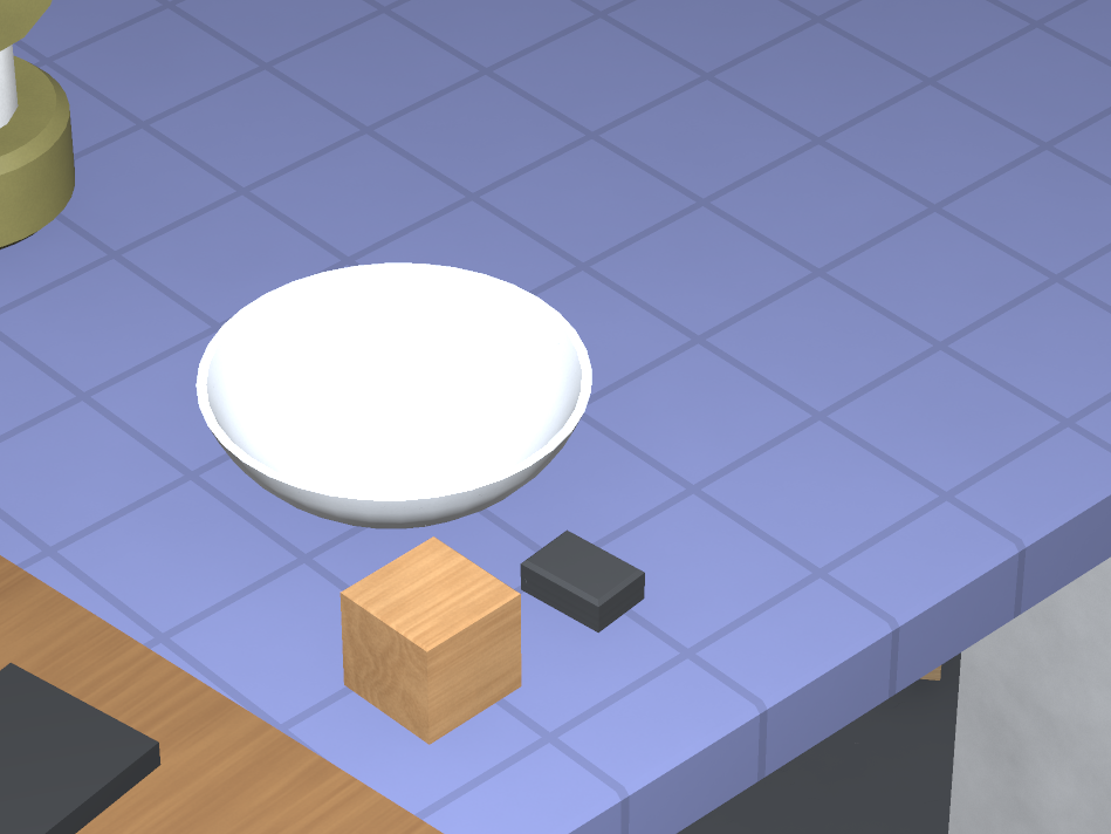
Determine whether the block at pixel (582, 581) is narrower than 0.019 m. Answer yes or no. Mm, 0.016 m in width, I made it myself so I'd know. yes
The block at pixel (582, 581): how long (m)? It's 0.023 m long.
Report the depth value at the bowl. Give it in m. The camera is 0.965 m from the bowl.
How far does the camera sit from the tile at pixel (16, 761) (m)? It's 0.864 m away.
